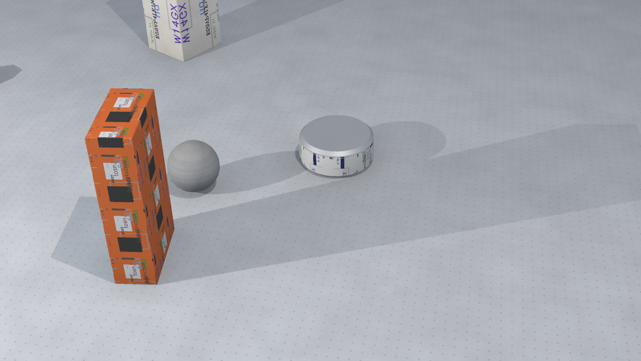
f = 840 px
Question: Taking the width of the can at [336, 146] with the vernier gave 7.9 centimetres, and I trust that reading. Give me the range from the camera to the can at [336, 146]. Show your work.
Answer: Physical size ≈ 7.9 cm (given)
Endpoints: (299, 146), (373, 146)
Size in pixels = 373 − 299 = 74 px
Depth = focal length × physical size / size in pixels = 840 × 7.9 / 74 = 89.7 cm
